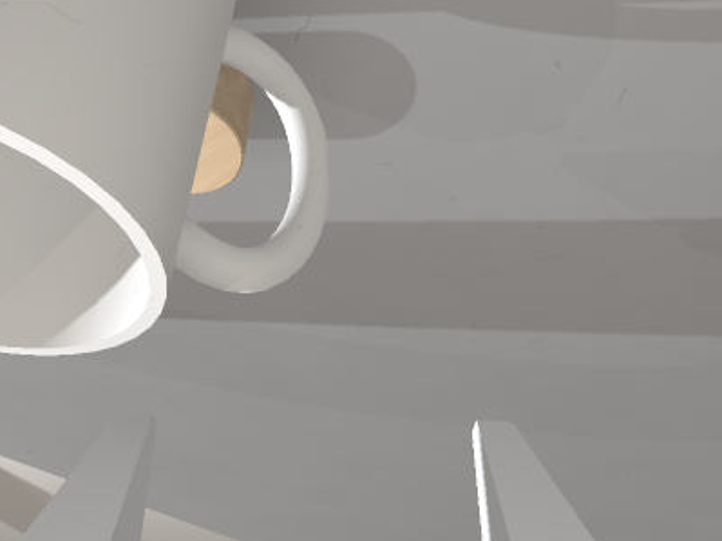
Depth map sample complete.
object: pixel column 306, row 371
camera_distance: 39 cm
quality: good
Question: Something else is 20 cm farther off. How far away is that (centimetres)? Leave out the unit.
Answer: 59

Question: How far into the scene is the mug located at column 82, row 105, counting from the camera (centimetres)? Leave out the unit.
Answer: 9

